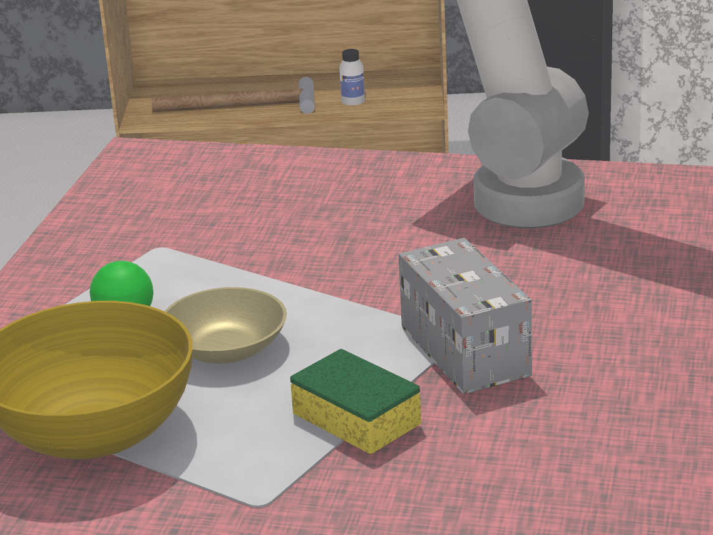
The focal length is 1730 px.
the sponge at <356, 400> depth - 136 cm.
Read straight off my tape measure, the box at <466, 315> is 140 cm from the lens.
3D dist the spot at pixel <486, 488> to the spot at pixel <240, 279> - 41 cm.
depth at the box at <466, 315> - 140 cm.
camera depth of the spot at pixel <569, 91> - 169 cm.
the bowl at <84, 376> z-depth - 146 cm.
